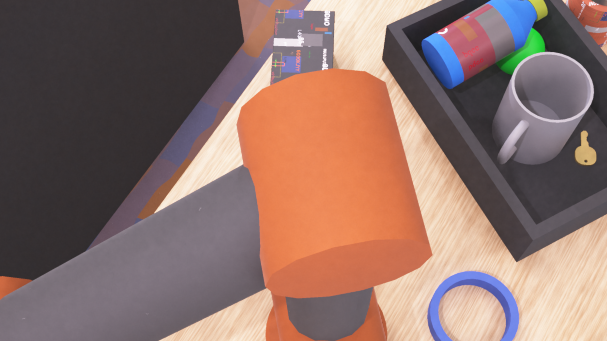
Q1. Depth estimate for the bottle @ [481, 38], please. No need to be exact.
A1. About 0.88 metres

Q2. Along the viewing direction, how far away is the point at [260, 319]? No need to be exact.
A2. About 0.87 metres

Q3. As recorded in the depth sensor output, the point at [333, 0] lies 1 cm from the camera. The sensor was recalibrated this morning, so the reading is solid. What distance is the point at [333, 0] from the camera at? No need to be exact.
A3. It looks closer to 1.04 metres, so I'd double-check that 1 cm.

